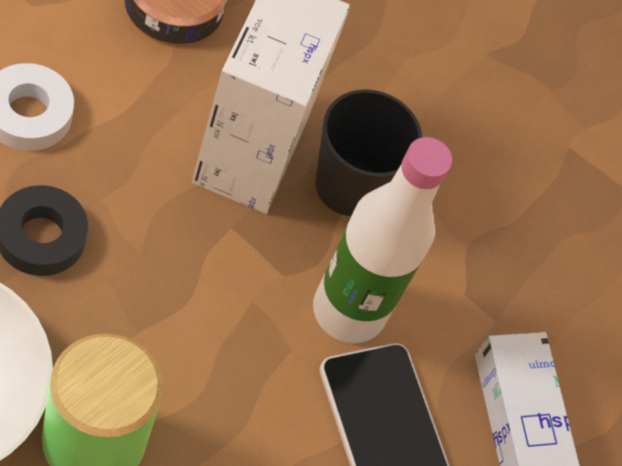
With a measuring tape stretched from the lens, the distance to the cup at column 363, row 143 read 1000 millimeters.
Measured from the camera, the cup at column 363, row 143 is 1000 millimeters away.
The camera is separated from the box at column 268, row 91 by 873 millimeters.
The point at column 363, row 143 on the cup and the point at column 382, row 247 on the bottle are 164 millimeters apart.
